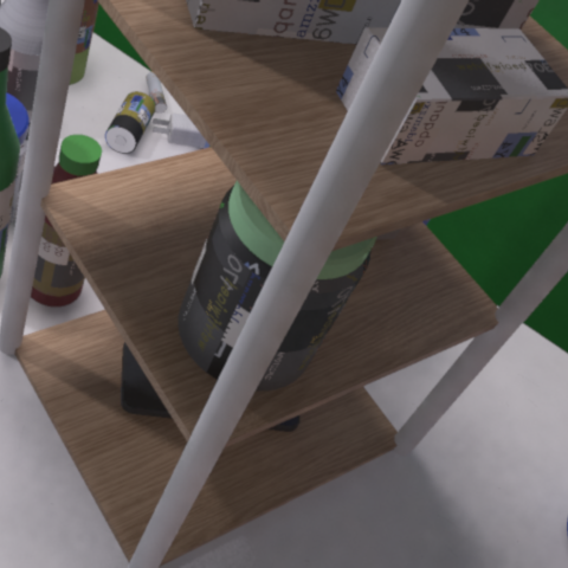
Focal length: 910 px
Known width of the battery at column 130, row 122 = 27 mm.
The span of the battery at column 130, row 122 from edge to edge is 27 mm.
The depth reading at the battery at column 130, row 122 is 775 mm.
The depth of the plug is 802 mm.
